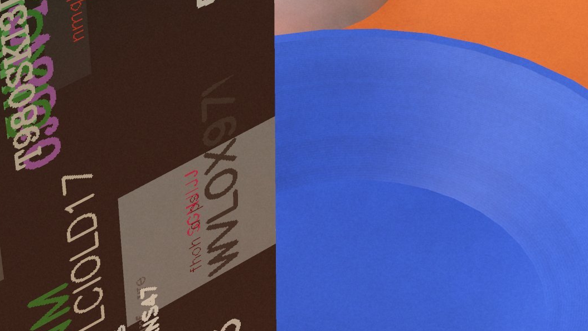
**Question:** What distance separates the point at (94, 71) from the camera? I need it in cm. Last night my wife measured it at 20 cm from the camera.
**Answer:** 20 cm

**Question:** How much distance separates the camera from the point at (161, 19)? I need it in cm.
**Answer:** 20.2 cm

